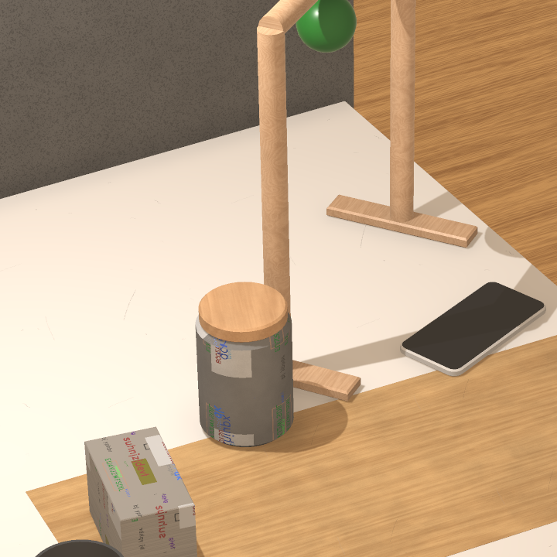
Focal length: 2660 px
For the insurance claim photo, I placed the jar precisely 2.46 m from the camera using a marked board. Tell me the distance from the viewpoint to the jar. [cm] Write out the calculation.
Distance = 246.0 cm (from the question)
Answer: 246.0 cm
